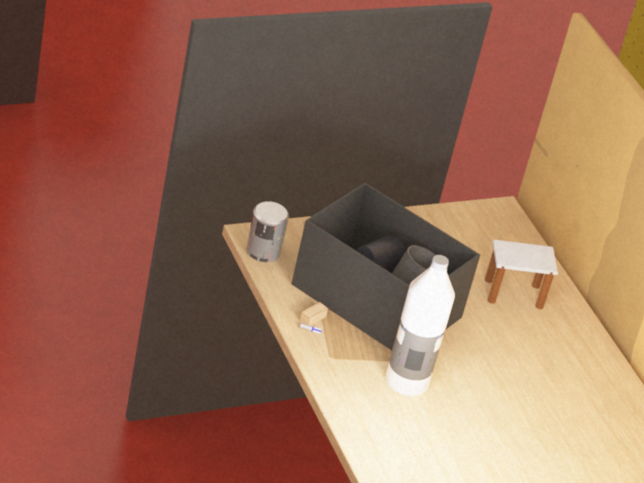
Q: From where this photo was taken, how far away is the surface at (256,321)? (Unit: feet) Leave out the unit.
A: 16.5
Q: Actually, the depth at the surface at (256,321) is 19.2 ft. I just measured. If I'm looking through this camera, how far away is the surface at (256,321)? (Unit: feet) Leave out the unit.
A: 19.2
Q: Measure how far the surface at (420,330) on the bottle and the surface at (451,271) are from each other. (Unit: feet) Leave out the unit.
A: 1.2
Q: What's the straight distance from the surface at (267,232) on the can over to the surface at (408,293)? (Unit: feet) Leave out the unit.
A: 1.6
